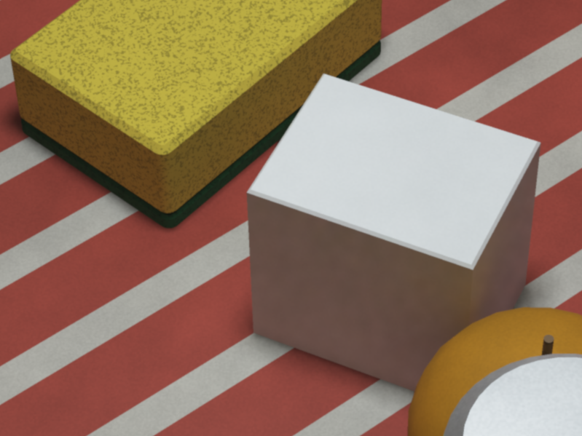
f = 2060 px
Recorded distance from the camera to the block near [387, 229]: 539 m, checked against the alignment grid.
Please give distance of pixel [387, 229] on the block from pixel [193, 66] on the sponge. It comes to 108 millimeters.
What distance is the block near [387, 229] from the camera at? It looks closer to 539 millimeters, so I'd double-check that 539 m.
